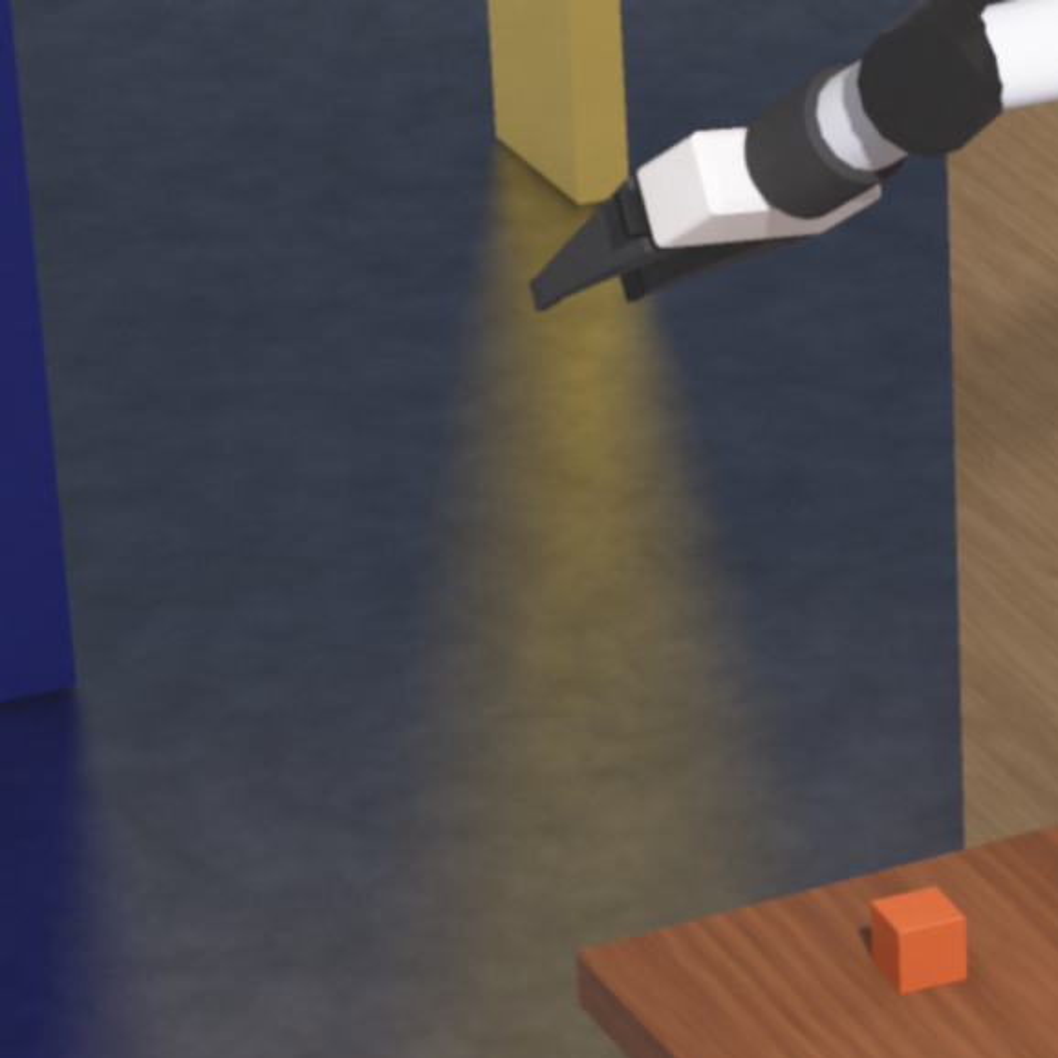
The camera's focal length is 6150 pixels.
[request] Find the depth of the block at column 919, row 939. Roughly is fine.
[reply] 264 cm
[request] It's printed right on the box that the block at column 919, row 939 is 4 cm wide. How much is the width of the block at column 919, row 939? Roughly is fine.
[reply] 4 cm
